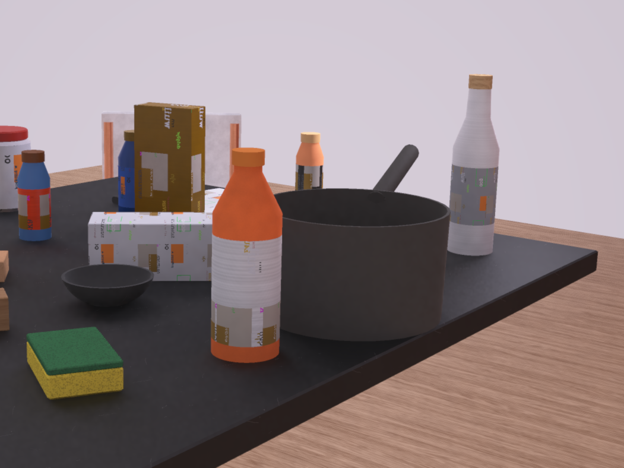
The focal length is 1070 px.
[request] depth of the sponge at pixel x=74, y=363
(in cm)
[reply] 88.1 centimetres
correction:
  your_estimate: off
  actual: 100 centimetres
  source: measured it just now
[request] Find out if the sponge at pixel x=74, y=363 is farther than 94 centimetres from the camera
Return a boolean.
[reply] True
